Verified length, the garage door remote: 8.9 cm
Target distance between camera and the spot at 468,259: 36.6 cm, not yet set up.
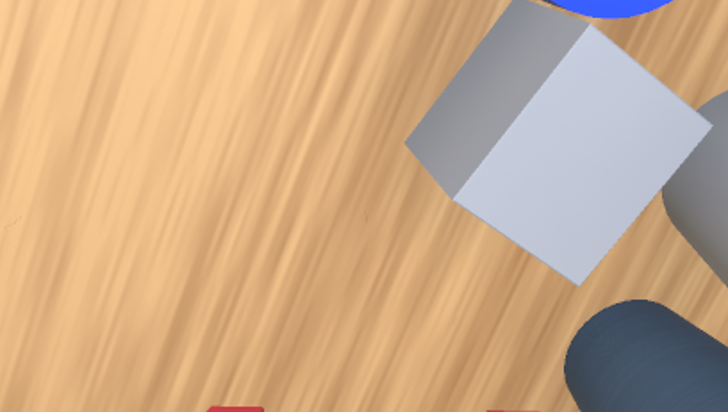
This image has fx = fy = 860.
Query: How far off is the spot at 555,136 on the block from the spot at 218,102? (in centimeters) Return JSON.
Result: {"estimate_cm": 9.8}
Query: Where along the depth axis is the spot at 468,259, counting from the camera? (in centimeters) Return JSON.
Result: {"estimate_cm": 28.9}
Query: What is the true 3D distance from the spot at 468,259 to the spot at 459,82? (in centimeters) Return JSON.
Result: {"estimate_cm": 6.3}
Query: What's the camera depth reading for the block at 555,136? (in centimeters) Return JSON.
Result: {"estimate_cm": 22.1}
